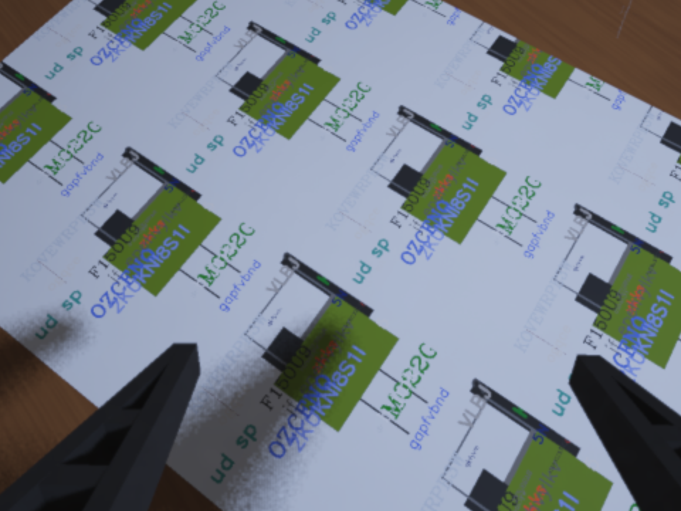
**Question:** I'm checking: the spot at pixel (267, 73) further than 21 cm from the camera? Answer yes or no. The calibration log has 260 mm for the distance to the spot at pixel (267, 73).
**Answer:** Yes.

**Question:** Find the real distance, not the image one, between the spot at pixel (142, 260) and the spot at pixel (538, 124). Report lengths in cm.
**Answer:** 21.3

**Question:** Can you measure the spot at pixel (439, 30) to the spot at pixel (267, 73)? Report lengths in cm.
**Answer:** 10.2

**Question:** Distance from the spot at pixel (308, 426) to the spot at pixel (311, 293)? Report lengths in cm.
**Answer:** 5.8

